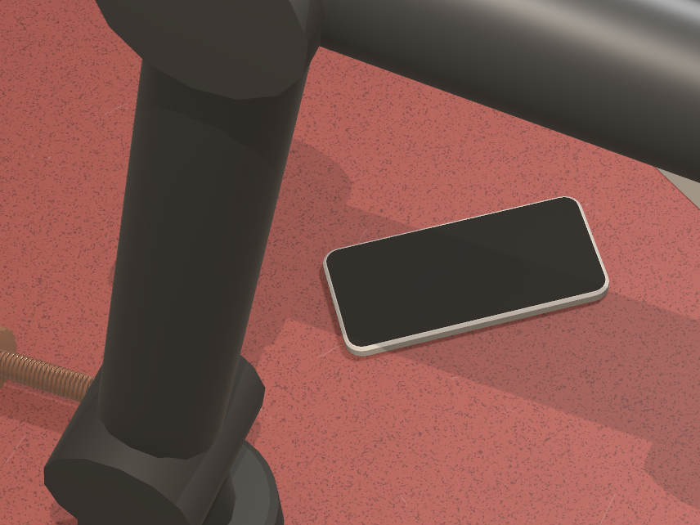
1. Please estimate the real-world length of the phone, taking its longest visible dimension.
15.3cm
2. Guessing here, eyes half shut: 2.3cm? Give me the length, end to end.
15.3cm
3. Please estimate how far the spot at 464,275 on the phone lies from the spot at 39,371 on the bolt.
24.1cm
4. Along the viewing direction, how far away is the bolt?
117.2cm
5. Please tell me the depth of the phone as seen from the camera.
122.5cm
